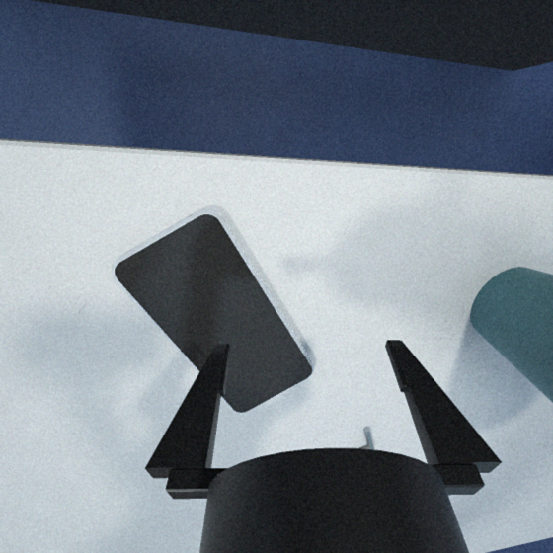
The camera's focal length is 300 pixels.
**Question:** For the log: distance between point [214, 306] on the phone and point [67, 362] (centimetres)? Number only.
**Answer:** 10.3

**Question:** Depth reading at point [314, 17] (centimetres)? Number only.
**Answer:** 63.6

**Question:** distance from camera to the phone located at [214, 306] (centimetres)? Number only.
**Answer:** 19

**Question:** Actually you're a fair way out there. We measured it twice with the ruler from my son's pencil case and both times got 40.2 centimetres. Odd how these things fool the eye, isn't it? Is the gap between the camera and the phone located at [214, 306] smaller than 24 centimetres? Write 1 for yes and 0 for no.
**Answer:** 0

